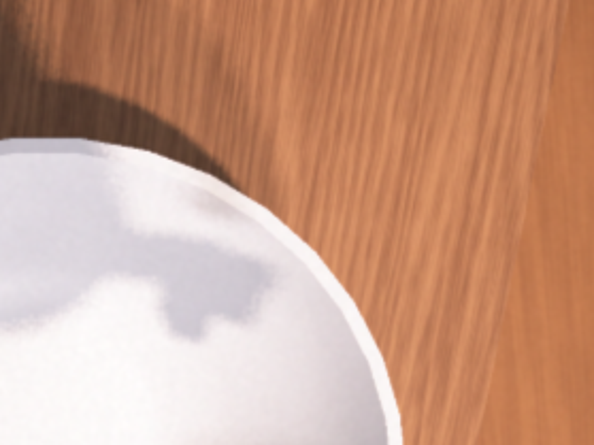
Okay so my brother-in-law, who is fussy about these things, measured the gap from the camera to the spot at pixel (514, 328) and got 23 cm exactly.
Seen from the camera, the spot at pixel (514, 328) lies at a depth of 23 cm.
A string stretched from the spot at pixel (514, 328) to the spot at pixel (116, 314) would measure 12.1 cm.
